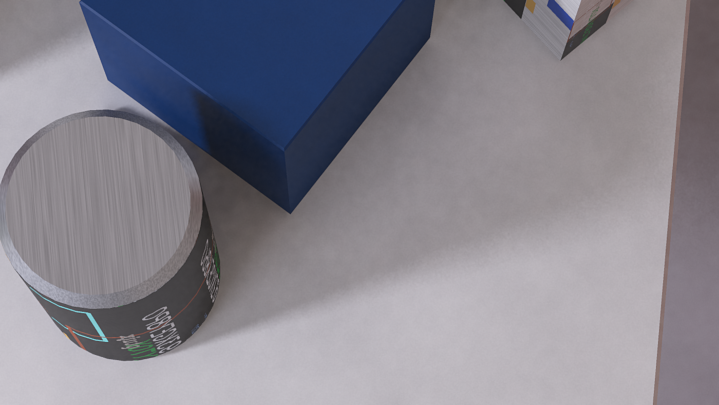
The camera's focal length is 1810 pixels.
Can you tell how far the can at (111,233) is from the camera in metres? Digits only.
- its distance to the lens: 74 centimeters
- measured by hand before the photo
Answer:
0.74
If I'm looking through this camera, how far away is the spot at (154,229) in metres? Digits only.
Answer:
0.741
